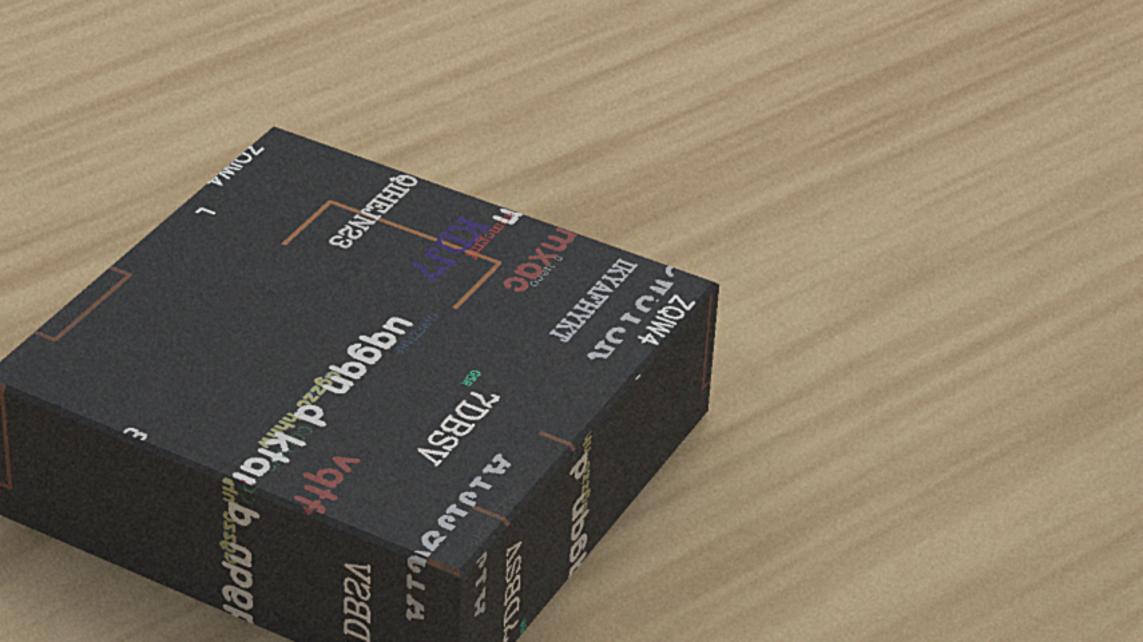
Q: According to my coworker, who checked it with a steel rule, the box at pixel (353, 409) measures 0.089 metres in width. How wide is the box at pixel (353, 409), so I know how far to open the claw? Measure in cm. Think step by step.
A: Real size ~ 8.9 cm (as stated)
So the width is 8.9 cm.
